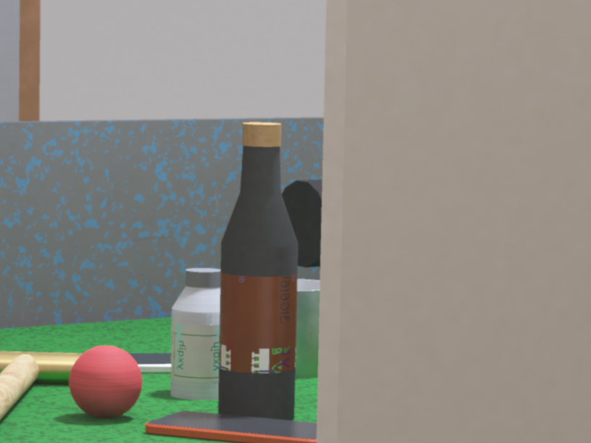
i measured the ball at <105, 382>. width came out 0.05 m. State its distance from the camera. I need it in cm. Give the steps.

True span = 5.0 cm (given)
Edges: (69, 382), (141, 382)
Apparent span = 141 - 69 = 72 px
Focal length: about 2550 px
Depth = focal length * true span / apparent span = 2550 * 5.0 / 72 = 177.1 cm
